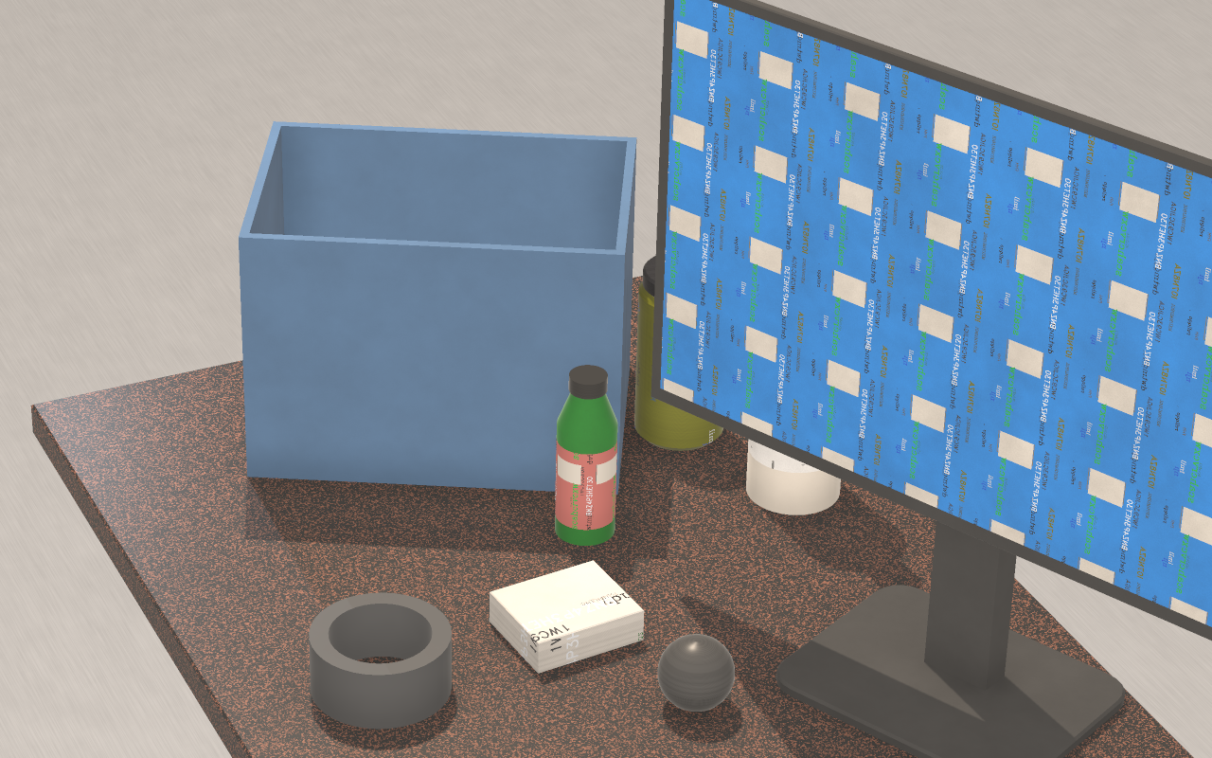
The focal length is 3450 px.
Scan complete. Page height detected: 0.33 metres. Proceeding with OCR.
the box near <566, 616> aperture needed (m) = 0.1
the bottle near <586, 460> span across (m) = 0.05
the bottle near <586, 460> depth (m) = 2.67
